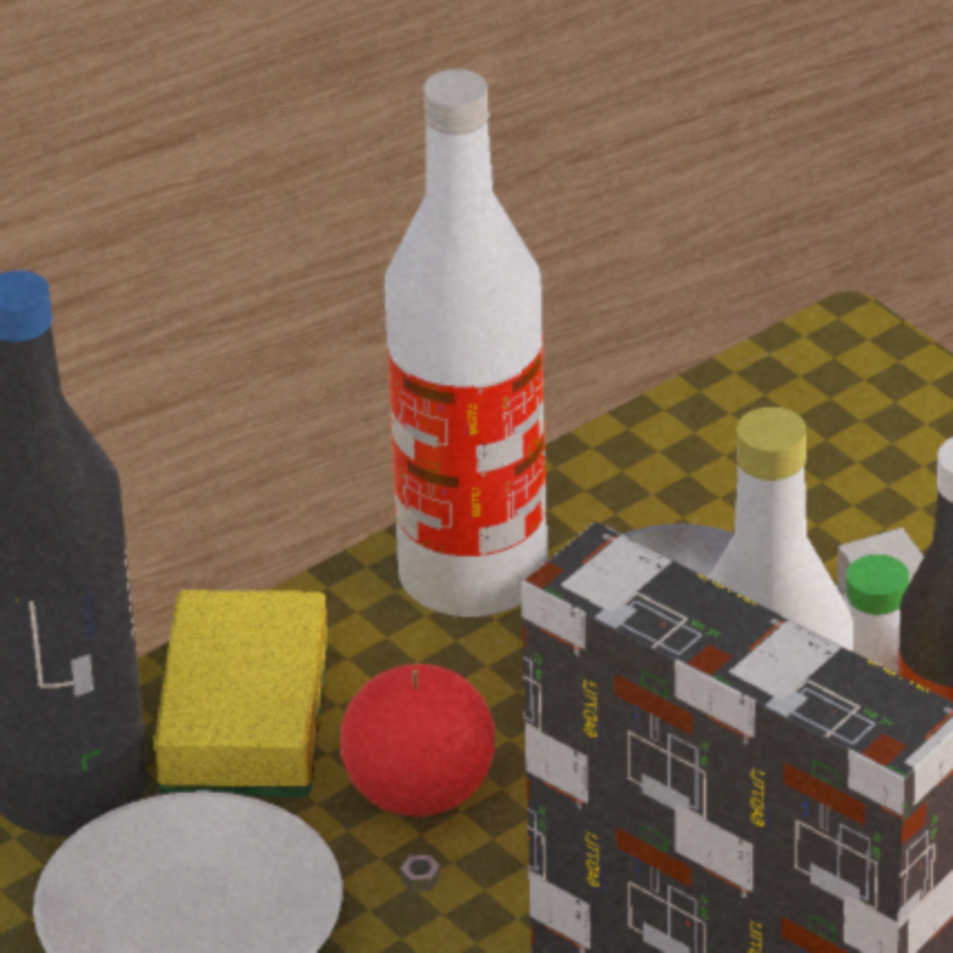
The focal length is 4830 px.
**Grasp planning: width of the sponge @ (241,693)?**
~0.08 m

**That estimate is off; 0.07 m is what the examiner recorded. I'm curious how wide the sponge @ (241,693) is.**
0.07 m

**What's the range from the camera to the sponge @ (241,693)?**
~2.14 m

